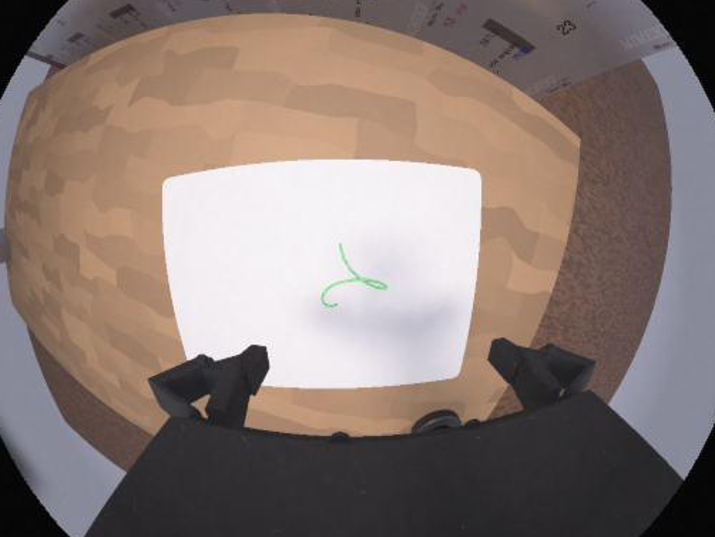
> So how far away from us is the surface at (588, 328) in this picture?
1420 mm.
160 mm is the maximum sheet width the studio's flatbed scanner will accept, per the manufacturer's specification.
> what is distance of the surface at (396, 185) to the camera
266 mm.
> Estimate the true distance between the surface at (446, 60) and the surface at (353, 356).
425 mm.
